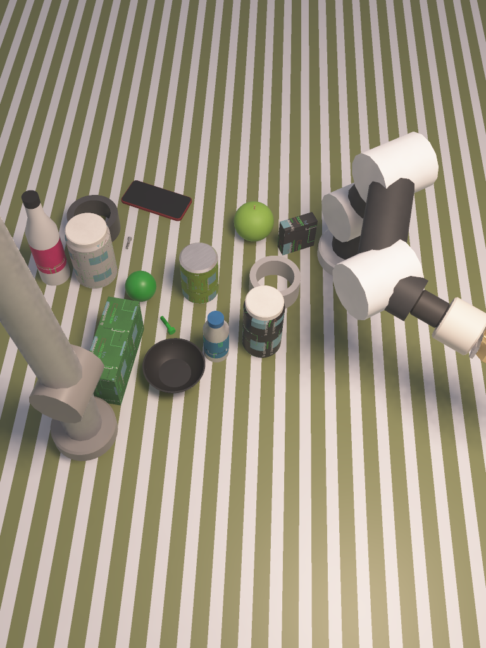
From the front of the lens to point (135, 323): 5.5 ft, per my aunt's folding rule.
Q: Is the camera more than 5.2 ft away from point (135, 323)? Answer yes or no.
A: yes
